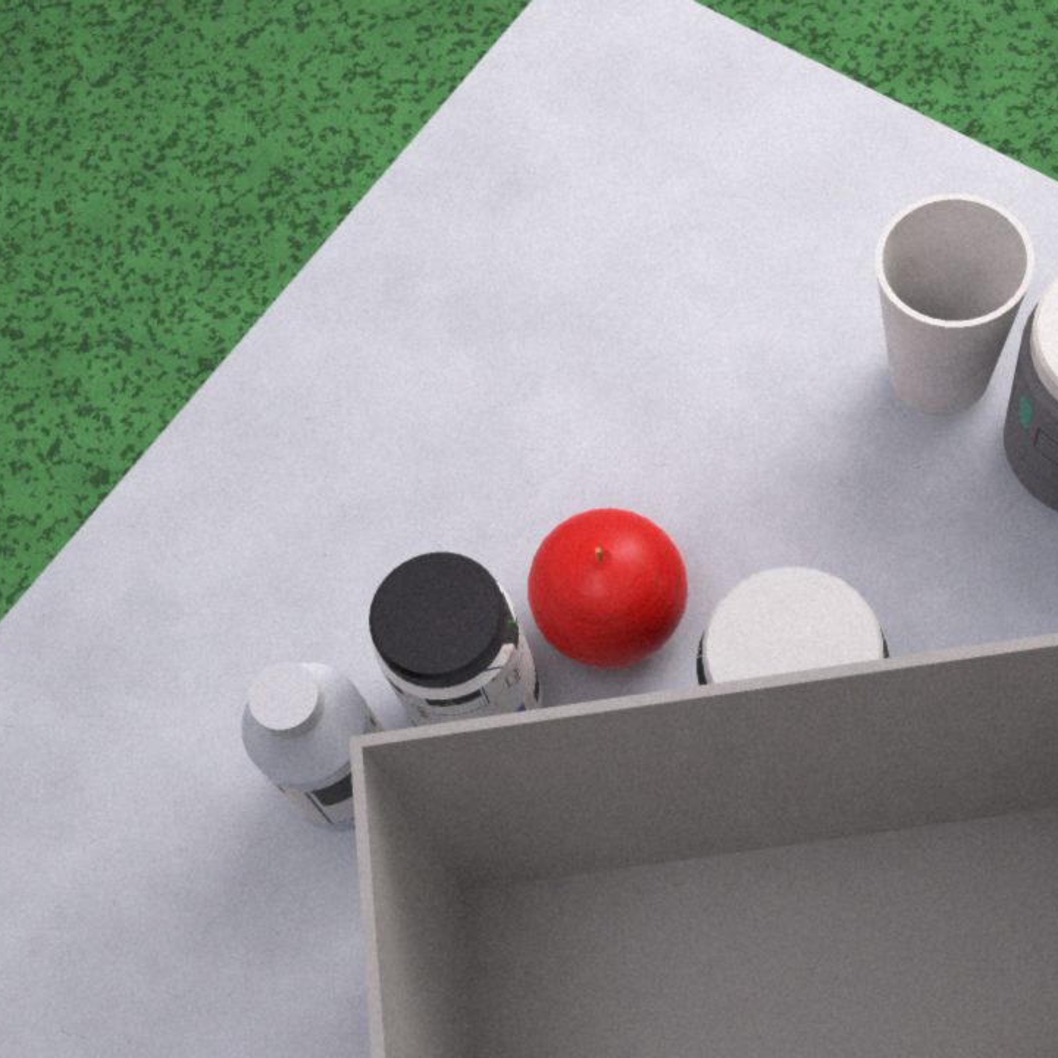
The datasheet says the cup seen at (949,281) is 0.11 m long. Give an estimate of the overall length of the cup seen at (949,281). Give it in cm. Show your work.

Actual span ≈ 11.0 cm (given)
Answer: 11.0 cm
